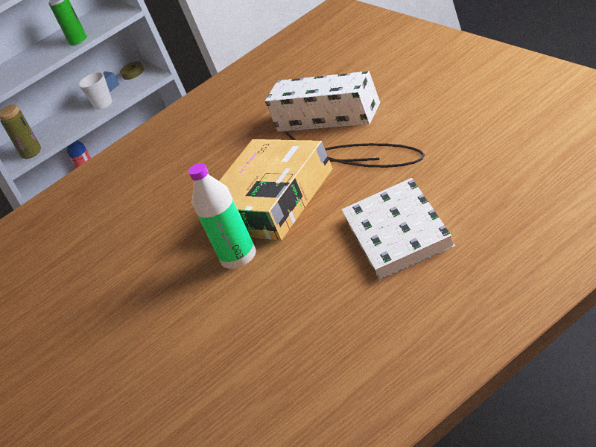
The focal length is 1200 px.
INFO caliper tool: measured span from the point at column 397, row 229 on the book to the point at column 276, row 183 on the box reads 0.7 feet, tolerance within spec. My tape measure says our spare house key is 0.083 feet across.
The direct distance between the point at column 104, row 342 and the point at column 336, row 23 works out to 2.7 feet.
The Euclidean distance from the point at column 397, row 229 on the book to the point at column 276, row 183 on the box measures 0.7 feet.
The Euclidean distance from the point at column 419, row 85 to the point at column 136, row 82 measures 3.5 feet.
